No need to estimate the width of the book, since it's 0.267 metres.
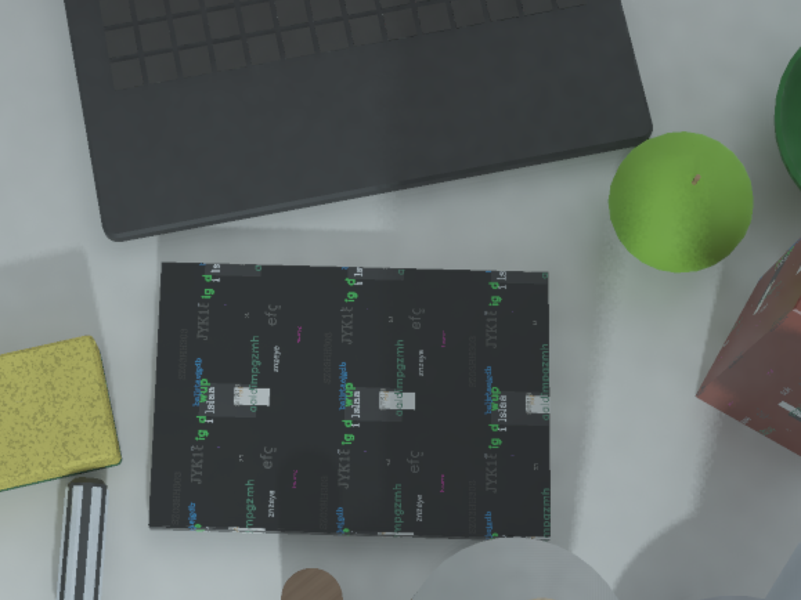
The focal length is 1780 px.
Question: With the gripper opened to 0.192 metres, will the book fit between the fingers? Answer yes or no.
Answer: No.

